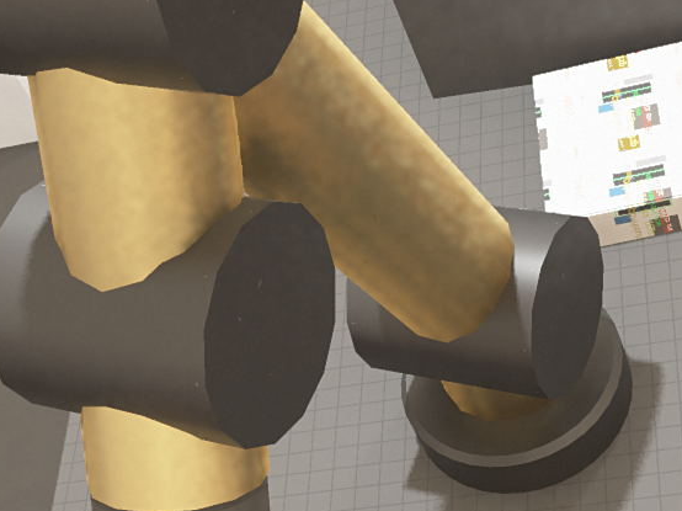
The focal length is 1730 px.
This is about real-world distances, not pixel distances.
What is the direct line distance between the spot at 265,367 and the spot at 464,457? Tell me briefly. Around 28.8 centimetres.
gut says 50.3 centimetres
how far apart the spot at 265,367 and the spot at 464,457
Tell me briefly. About 28.8 centimetres, straight-line.
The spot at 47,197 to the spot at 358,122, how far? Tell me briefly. Close to 12.4 centimetres.
